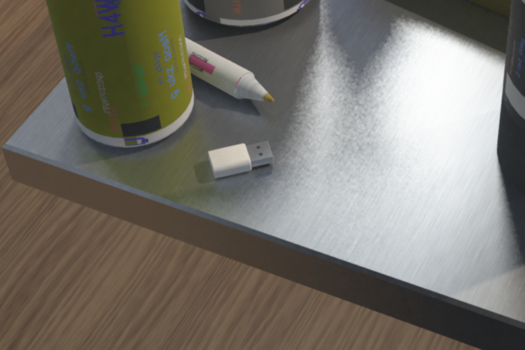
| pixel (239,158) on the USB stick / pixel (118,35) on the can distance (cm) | 9.1 |
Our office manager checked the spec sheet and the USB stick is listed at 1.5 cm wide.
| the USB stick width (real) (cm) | 1.5 |
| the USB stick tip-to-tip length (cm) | 3.1 |
